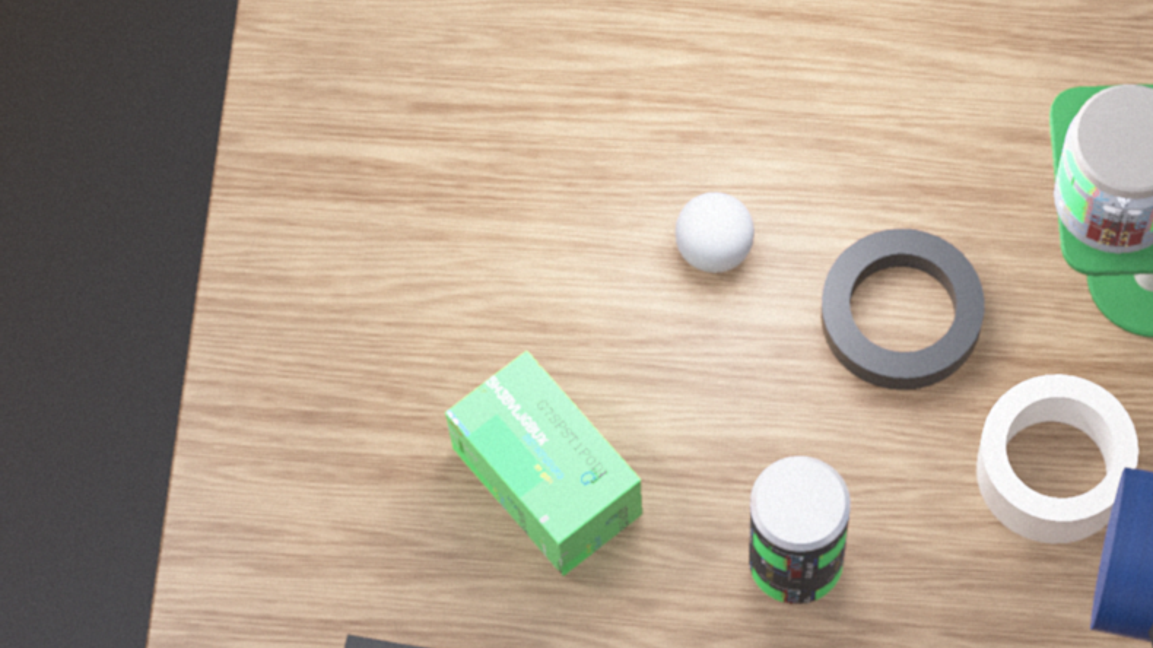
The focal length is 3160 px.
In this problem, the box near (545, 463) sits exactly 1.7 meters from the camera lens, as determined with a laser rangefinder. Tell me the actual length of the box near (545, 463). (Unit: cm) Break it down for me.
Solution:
Distance from the camera = 170.0 cm (from the question)
Edges: (479, 386), (611, 539)
Apparent size = √((611 − 479)² + (539 − 386)²) = 202 px
True size = distance from the camera × apparent size ÷ focal length = 170.0 × 202 ÷ 3160 = 10.9 cm
